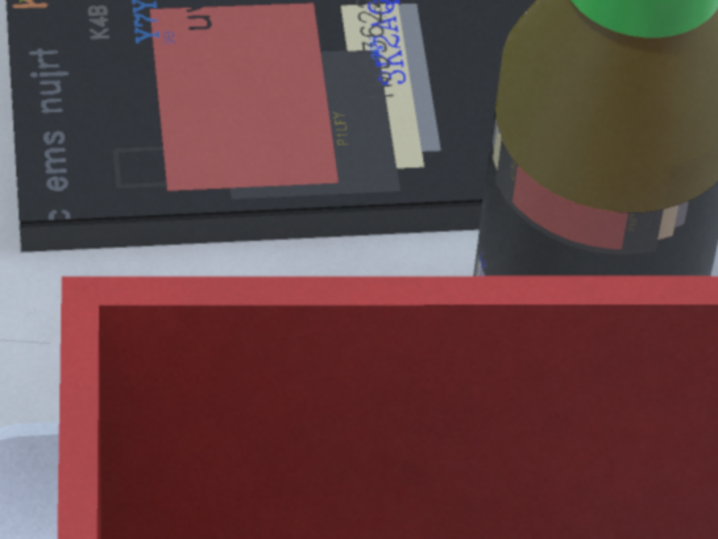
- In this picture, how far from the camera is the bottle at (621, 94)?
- Roughly 59.5 cm
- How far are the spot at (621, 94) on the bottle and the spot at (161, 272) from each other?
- Roughly 13.7 cm
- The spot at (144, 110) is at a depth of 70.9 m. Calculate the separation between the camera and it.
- About 70.9 cm, going by the photo. Is 70.9 m a typo?
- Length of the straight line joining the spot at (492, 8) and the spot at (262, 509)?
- Roughly 30.7 cm
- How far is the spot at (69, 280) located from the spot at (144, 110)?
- Roughly 30.2 cm
